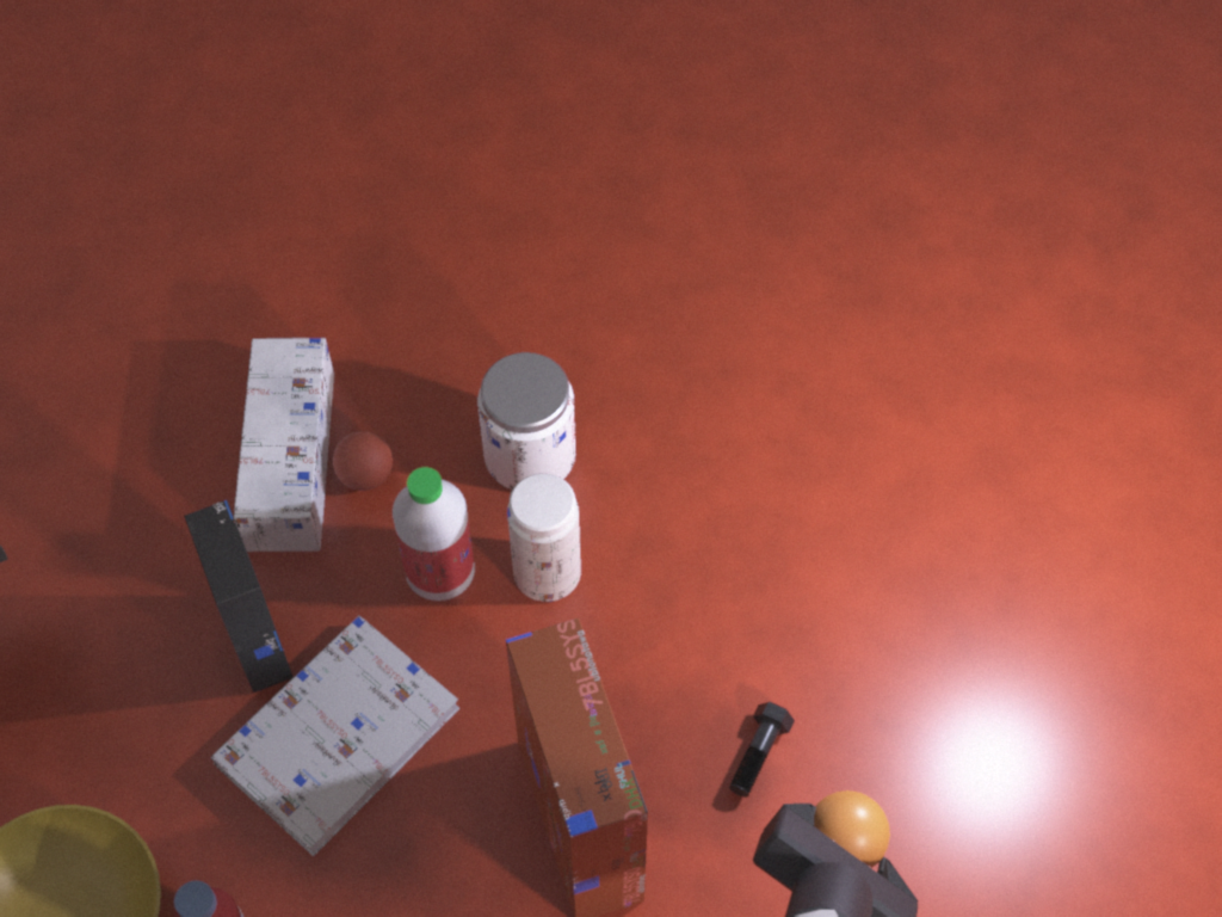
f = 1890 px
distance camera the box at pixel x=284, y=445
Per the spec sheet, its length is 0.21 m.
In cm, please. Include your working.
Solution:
Physical size ≈ 21.0 cm (as stated)
Opposite edges: (275, 550), (292, 340)
Apparent size = √((292 − 275)² + (550 − 340)²) = 211 px
Distance = focal length × physical size ÷ apparent size = 1890 × 21.0 ÷ 211 = 188.1 cm
